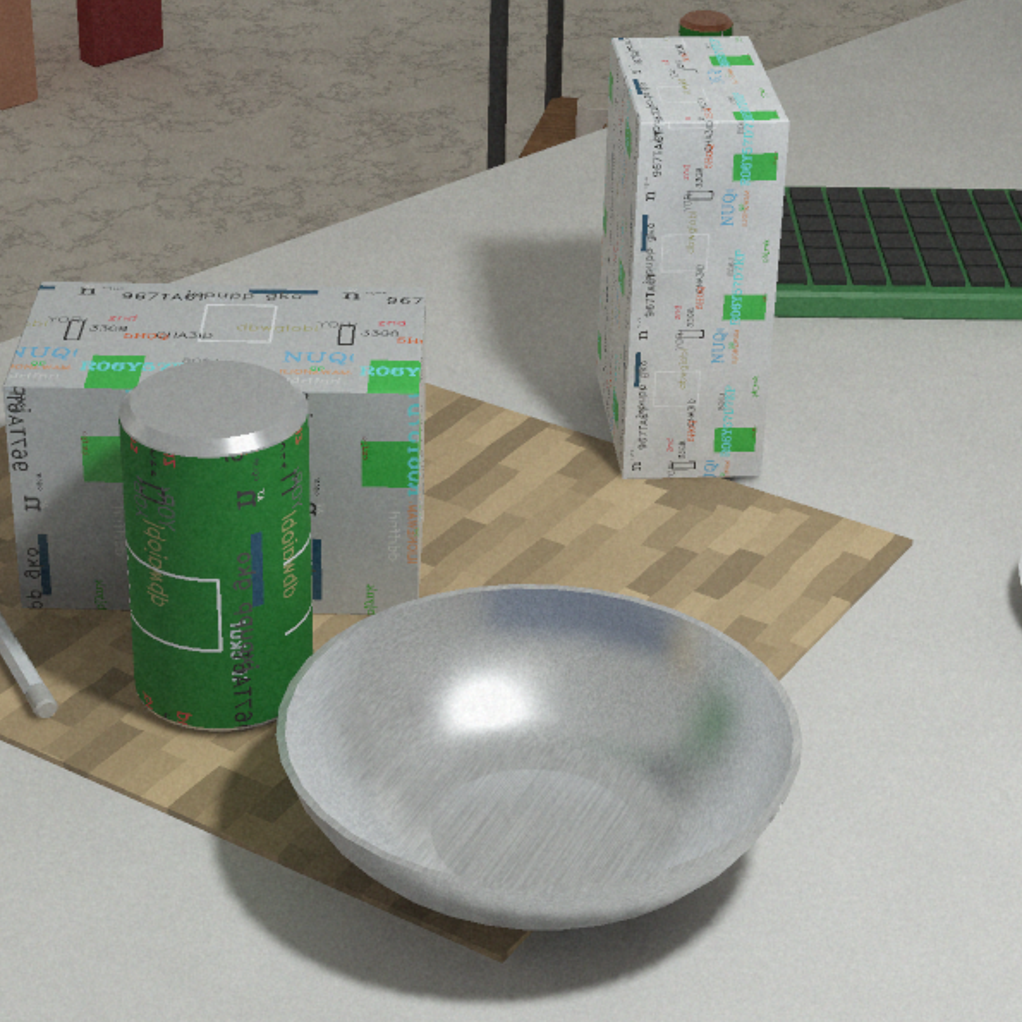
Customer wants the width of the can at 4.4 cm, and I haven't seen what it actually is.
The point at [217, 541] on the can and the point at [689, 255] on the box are 26.2 cm apart.
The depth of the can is 88.4 cm.
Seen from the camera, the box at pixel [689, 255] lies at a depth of 104.2 cm.
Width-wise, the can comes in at 6.4 cm.
